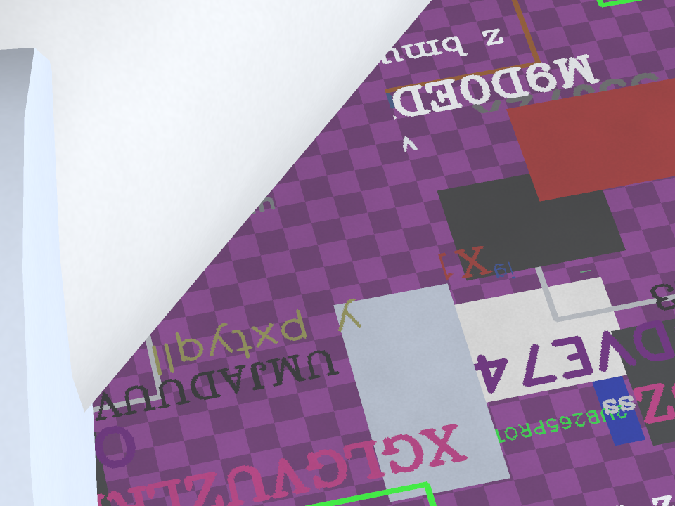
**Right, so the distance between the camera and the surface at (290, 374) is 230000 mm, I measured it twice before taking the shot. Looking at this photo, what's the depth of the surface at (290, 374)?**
Roughly 826 mm. The 230000 mm figure must have the wrong number or unit.

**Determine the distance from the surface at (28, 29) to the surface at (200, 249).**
roughly 41 mm

